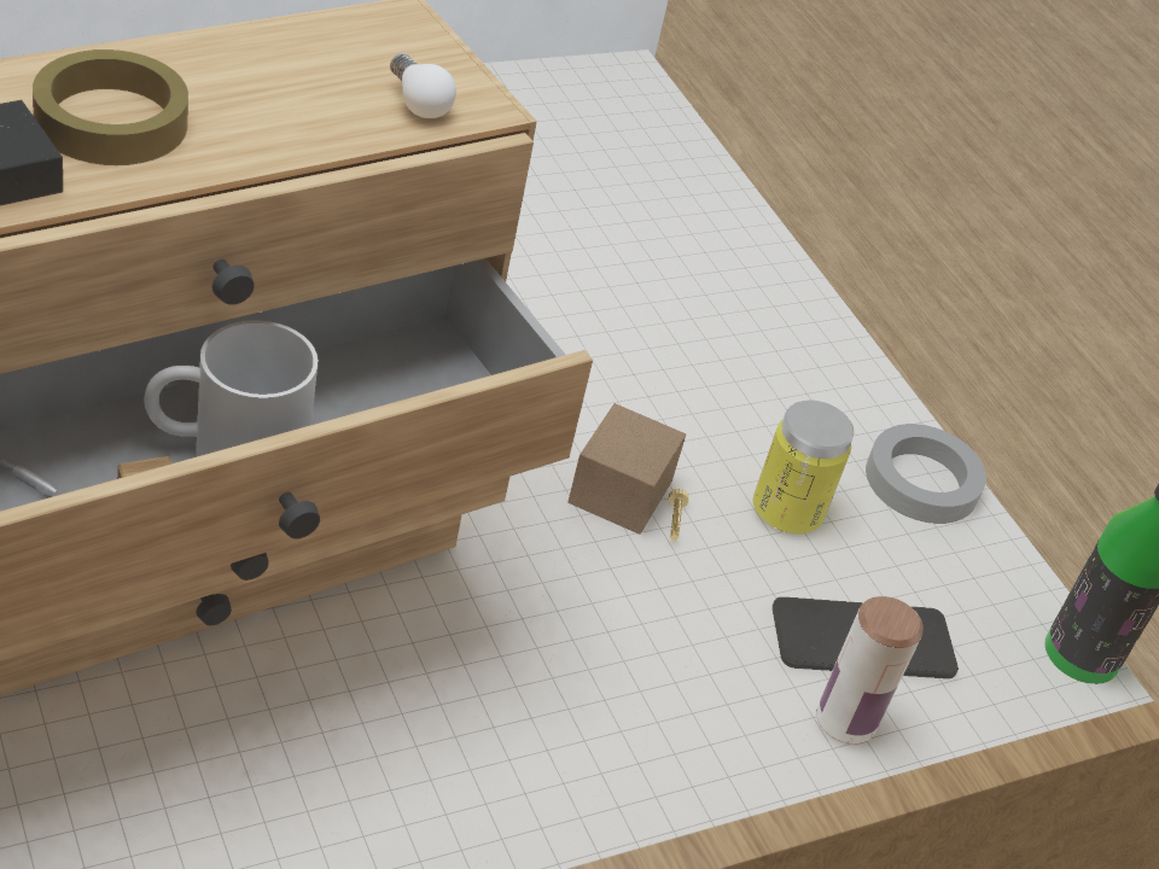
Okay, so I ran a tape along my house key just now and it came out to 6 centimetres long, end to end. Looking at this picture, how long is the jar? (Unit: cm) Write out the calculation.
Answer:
Distance ~ 162.8 cm
Edges: (781, 530), (826, 404)
Apparent size = sqrt((826 - 781)**2 + (530 - 404)**2) = 134 px
Focal length ~ 1780 px
Actual size = distance * apparent size / focal length = 162.8 * 134 / 1780 = 12.3 cm
